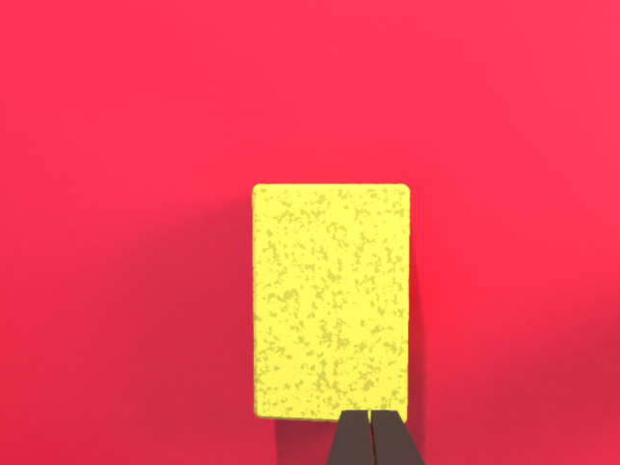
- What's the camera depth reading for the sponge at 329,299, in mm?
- ~225 mm.
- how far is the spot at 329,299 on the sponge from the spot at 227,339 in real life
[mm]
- ~73 mm.
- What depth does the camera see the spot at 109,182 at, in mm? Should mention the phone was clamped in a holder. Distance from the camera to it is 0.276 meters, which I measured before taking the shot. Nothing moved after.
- 276 mm.
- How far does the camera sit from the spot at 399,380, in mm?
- ~222 mm.
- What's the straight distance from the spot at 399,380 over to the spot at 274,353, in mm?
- ~54 mm.
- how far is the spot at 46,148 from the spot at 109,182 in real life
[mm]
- ~38 mm.
